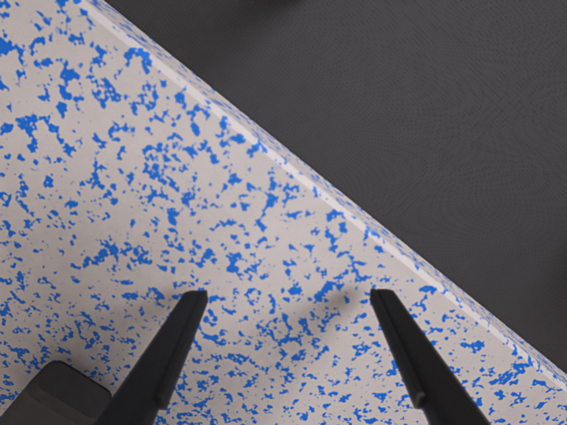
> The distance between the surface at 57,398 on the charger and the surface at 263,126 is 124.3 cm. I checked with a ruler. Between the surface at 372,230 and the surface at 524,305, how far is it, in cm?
190.6
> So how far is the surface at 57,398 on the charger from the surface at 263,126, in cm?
124.3
